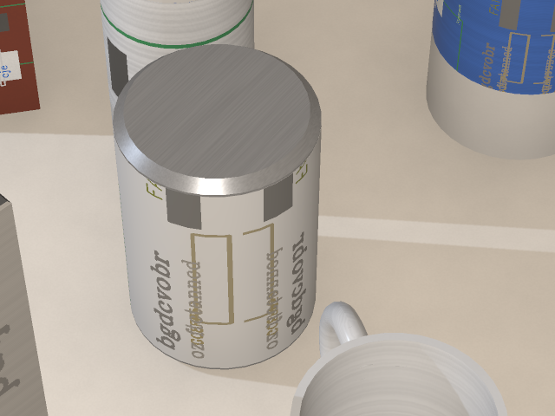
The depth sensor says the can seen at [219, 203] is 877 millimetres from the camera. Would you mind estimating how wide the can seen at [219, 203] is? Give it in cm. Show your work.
Depth ~ 87.7 cm (as stated)
Edges: (120, 206), (318, 206)
Size in the image = 318 - 120 = 198 px
Focal length ~ 1730 px
Real size = depth * size in the image / focal length = 87.7 * 198 / 1730 = 10.0 cm
